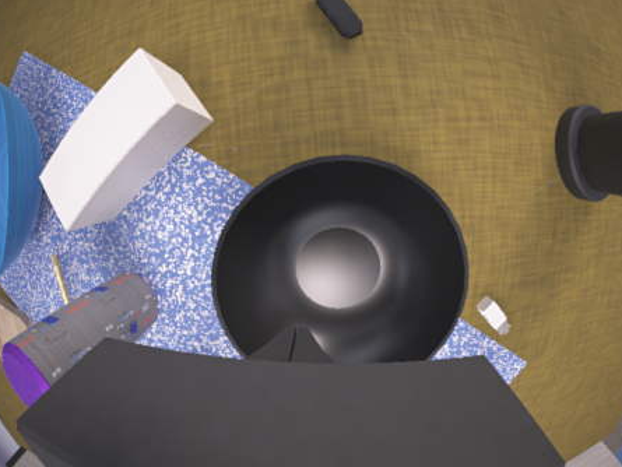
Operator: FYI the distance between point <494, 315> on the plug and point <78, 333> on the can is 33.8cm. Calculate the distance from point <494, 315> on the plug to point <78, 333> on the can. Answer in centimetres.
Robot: Straight line: 33.8cm.
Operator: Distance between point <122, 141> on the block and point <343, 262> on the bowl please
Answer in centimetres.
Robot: I get 18.6cm.
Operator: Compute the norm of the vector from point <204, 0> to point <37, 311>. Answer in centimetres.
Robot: I get 42.8cm.
